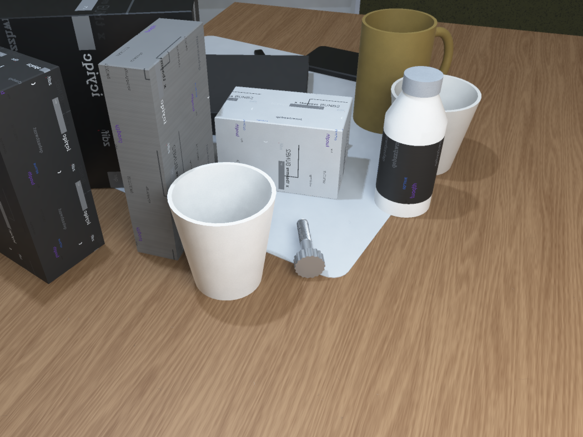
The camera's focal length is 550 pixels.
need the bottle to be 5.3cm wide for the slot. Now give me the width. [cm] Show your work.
Distance ≈ 45.7 cm
Edges: (382, 135), (441, 147)
Size in the image = √((441 − 382)² + (147 − 135)²) = 60 px
Actual size = distance × size in the image / focal length = 45.7 × 60 / 550 = 5.0 cm
